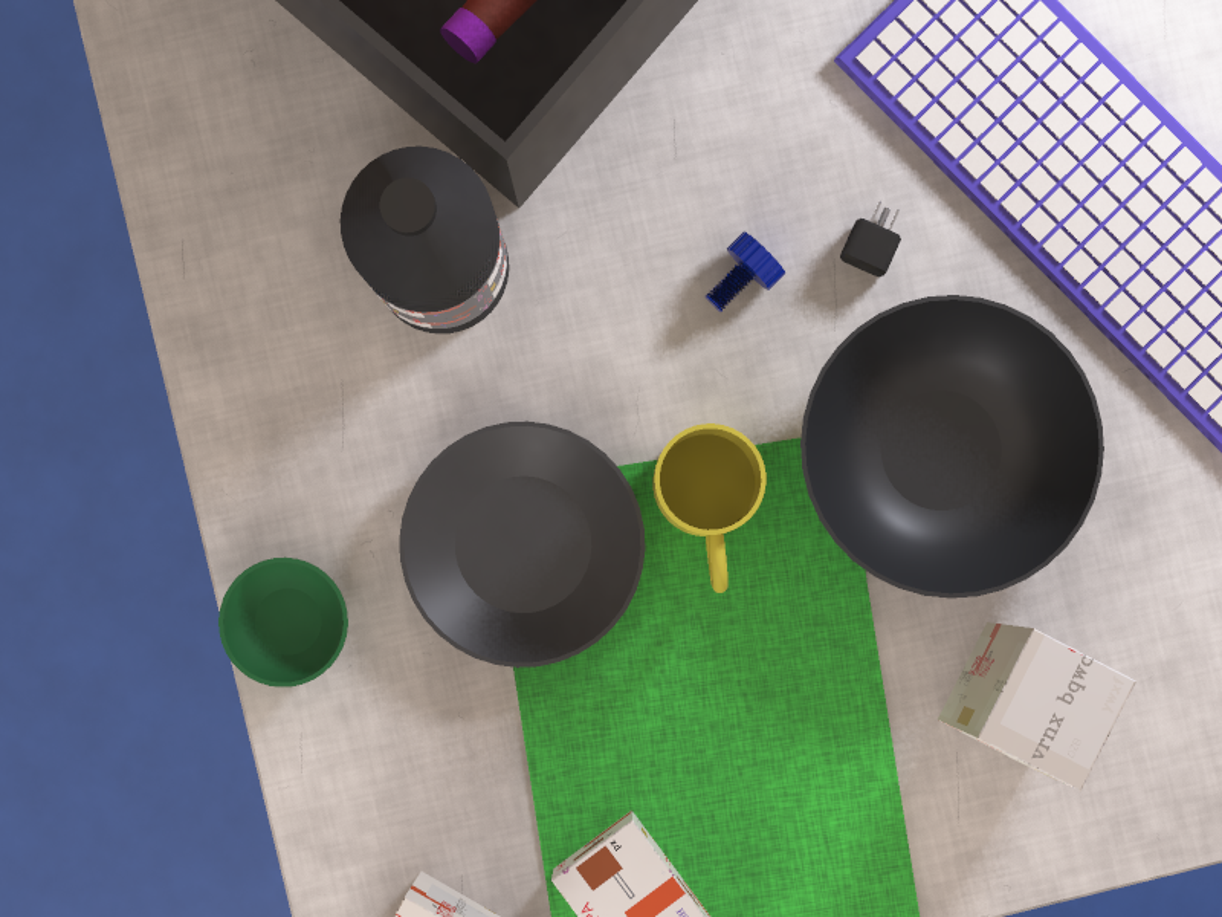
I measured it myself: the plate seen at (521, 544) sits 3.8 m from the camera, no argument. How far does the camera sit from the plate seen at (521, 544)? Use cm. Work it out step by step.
Distance from the camera = 380.0 cm (your figure)
Answer: 380.0 cm
